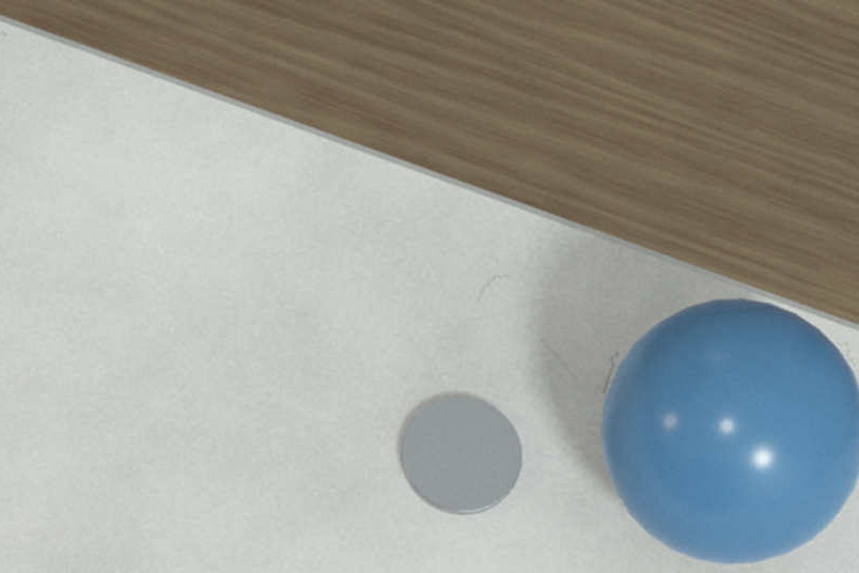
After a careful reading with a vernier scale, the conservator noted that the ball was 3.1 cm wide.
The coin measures 1.5 cm across.
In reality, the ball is 3.1 cm wide.
